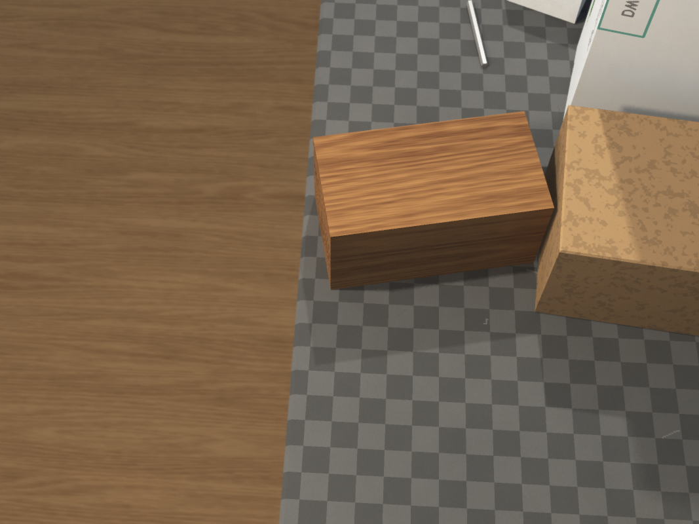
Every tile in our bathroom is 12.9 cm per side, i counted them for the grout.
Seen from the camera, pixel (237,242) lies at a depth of 151.5 cm.
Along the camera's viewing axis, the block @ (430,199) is 41.8 cm out.
